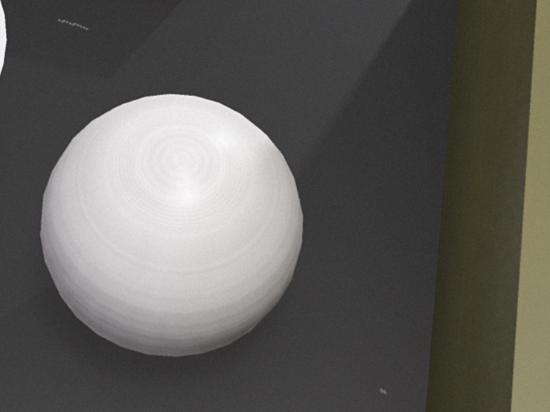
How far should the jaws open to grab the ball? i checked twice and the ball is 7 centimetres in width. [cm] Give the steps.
True size ≈ 7.0 cm (given)
So the width is 7.0 cm.
